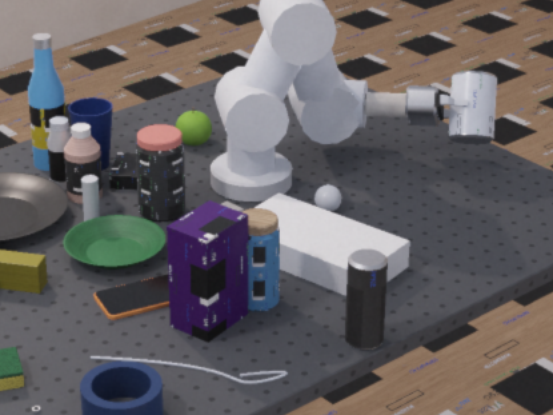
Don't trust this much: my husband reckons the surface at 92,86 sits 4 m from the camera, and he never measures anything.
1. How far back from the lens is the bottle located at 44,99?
2.34 m.
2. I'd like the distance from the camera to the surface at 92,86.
4.89 m.
